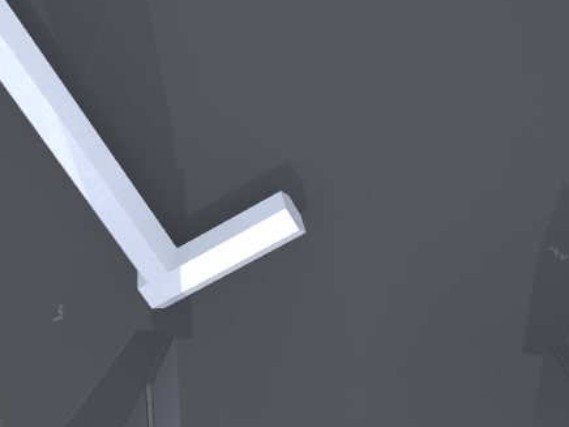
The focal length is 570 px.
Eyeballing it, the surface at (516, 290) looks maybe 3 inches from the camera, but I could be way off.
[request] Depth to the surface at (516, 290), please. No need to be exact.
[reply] 4 inches.
